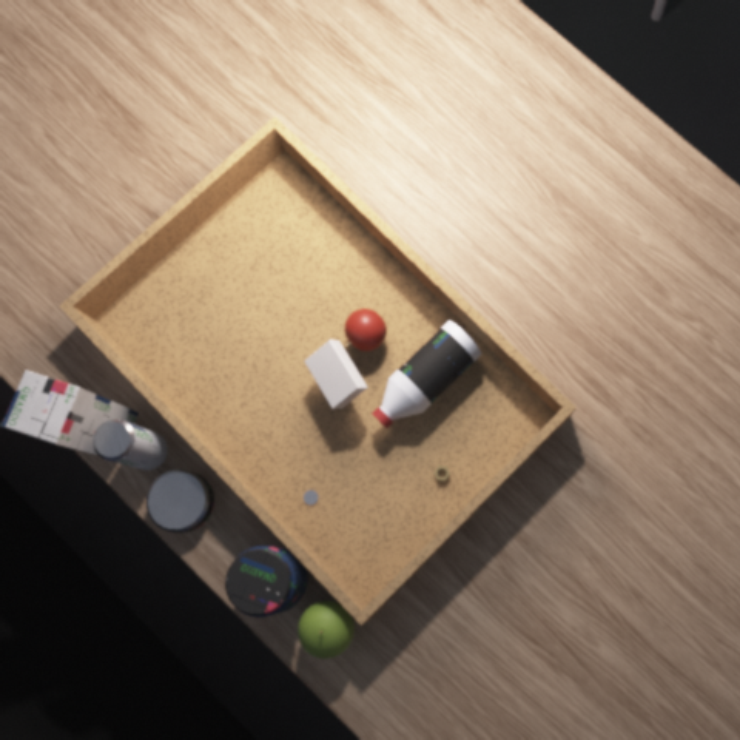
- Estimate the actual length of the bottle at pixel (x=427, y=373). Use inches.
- Around 6.5 inches, longest side.
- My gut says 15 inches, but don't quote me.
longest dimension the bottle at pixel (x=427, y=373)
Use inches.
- around 6.5 inches
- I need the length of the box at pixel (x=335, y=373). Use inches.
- About 3.2 inches.
